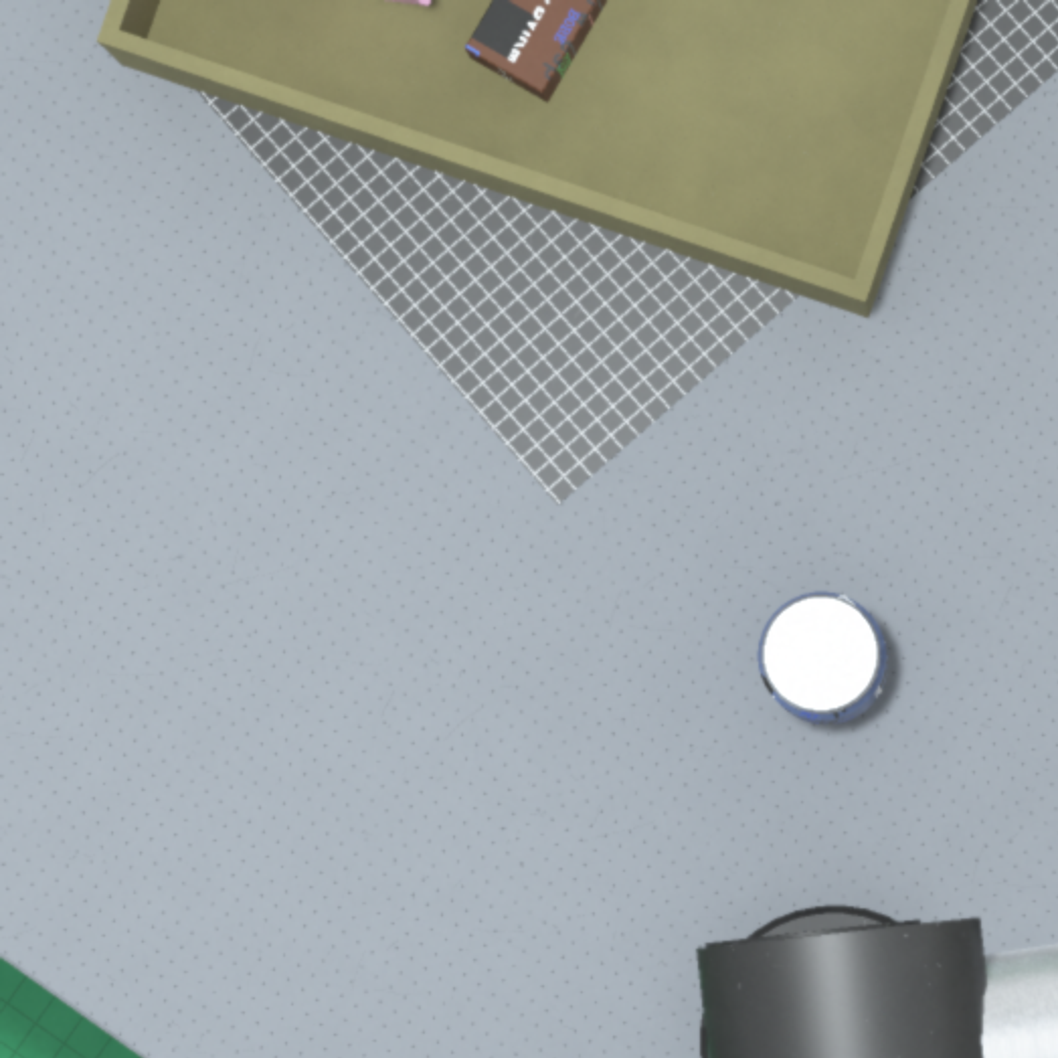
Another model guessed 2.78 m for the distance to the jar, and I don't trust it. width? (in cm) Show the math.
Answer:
Distance ≈ 255.9 cm
Endpoints: (759, 658), (887, 658)
Apparent size = 887 − 759 = 128 px
Focal length ≈ 5280 px
Real size = distance × apparent size / focal length = 255.9 × 128 / 5280 = 6.2 cm
